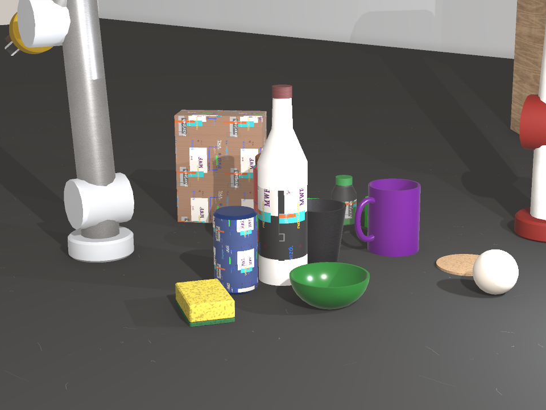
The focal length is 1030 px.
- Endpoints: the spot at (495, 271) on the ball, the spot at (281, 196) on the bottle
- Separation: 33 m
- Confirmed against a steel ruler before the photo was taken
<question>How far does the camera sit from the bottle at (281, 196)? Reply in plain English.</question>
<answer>Roughly 154 cm from the viewpoint.</answer>
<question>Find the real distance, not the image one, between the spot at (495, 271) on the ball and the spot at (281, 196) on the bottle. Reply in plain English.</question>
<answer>Roughly 33 cm. The 33 m figure must have the wrong number or unit.</answer>
